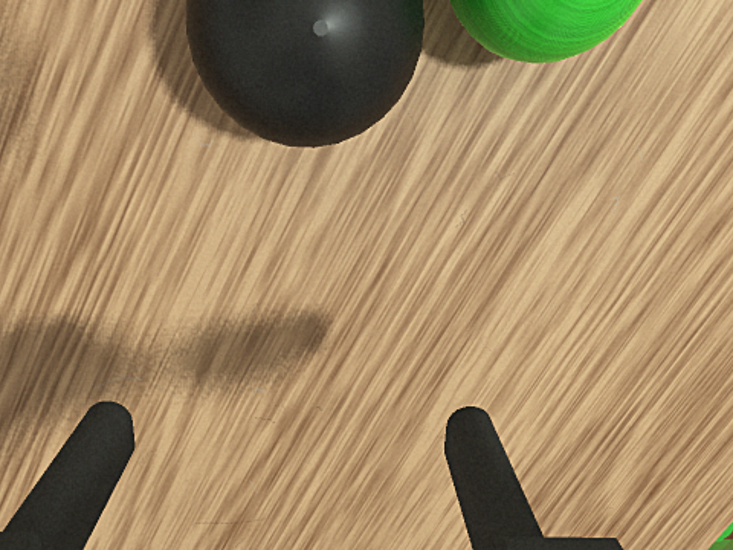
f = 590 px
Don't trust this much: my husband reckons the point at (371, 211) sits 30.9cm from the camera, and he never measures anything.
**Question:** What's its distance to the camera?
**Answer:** approximately 25.2cm

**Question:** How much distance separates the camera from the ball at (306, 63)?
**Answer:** approximately 15.6cm

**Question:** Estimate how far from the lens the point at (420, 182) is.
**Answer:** approximately 25.1cm

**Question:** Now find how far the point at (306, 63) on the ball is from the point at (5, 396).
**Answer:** approximately 20.2cm

